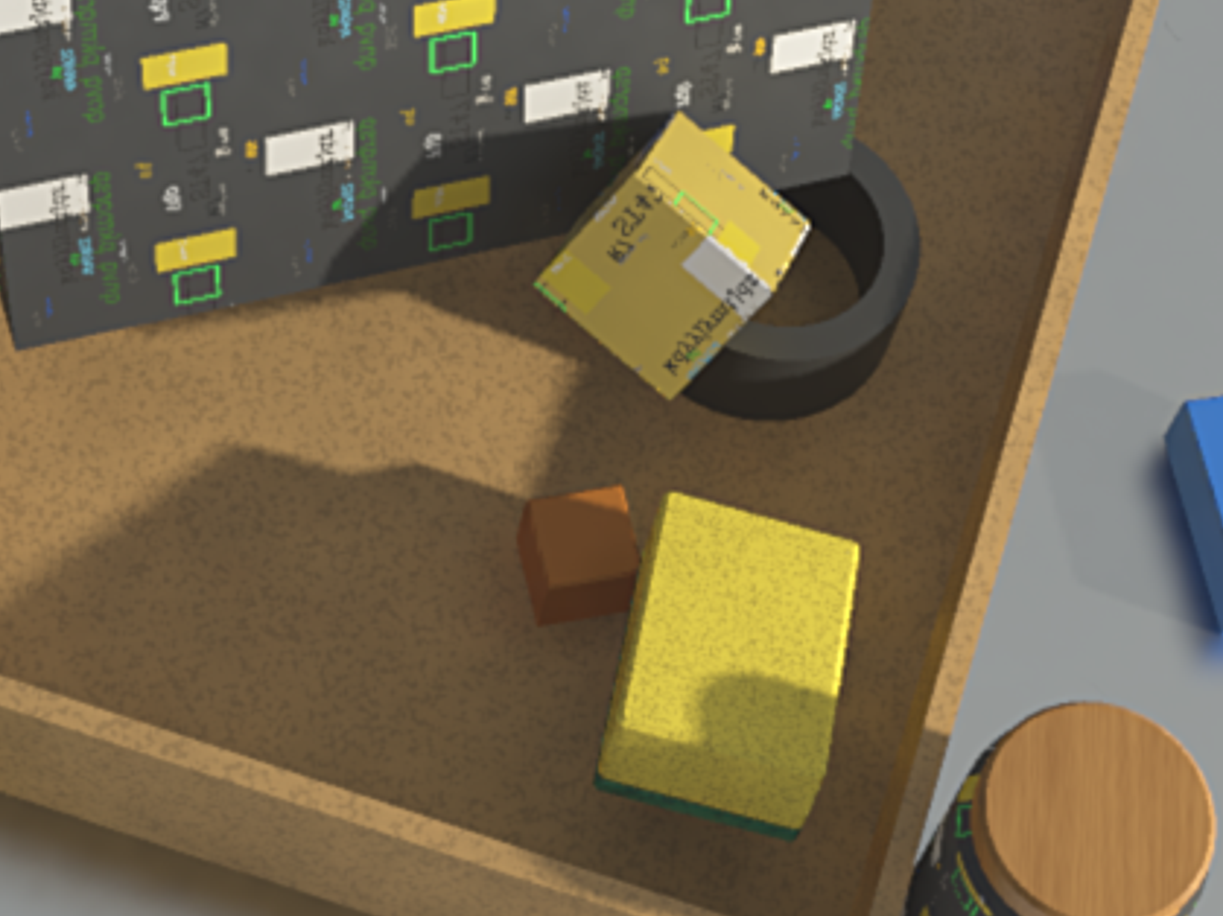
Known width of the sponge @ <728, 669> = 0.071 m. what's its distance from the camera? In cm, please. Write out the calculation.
Physical span ~ 7.1 cm (as stated)
Endpoints: (622, 643), (836, 689)
Span in pixels = sqrt((836 - 622)**2 + (689 - 643)**2) = 219 px
Focal length ~ 3720 px
Distance from the camera = focal length * physical span / span in pixels = 3720 * 7.1 / 219 = 120.6 cm
